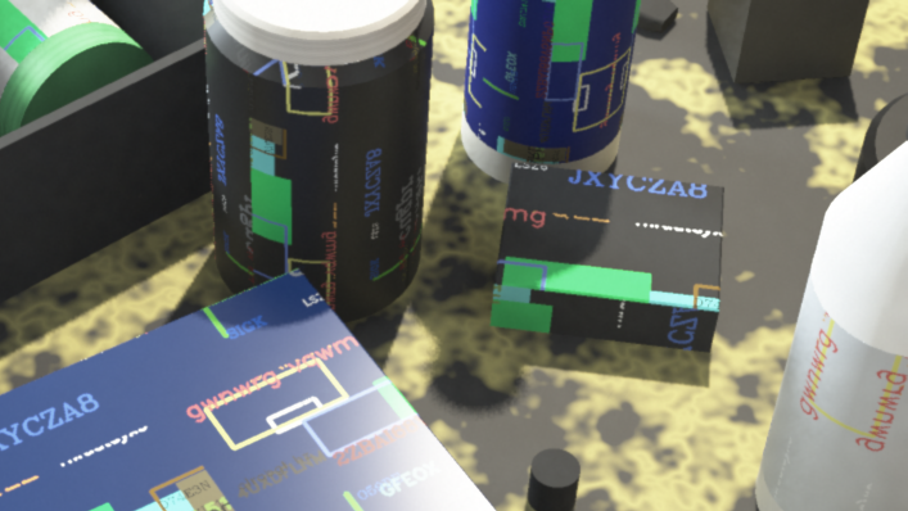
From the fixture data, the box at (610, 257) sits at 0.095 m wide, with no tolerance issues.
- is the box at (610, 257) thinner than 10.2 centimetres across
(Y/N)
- Y
